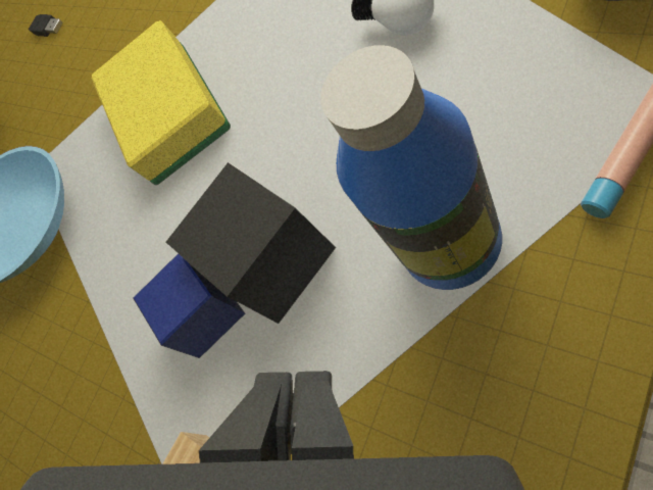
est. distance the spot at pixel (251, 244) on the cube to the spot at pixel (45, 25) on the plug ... 36.5 centimeters
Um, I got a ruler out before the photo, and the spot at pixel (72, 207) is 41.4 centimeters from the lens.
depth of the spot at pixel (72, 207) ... 41.4 centimeters
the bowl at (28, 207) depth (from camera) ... 42.8 centimeters
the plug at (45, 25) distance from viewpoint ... 51 centimeters
